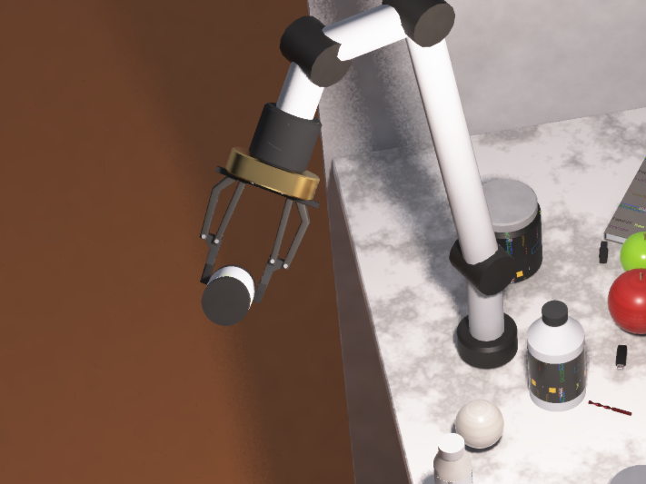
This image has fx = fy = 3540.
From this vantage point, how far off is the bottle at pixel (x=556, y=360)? 4.06 m
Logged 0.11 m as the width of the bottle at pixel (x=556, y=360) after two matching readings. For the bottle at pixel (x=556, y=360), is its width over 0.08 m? Yes
